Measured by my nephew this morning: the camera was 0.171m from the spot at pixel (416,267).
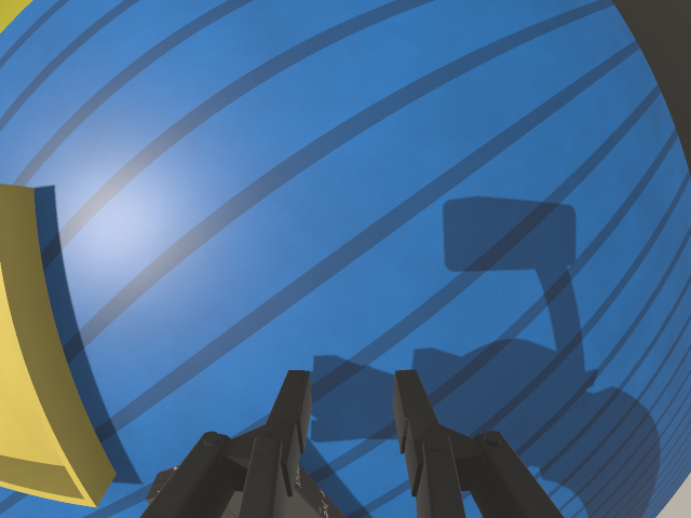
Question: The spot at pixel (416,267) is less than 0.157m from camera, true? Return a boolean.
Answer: False

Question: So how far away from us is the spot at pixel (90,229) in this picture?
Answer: Around 0.14m

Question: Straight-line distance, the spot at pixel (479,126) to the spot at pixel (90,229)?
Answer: Around 0.222m

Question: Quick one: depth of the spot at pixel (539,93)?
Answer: Around 0.175m

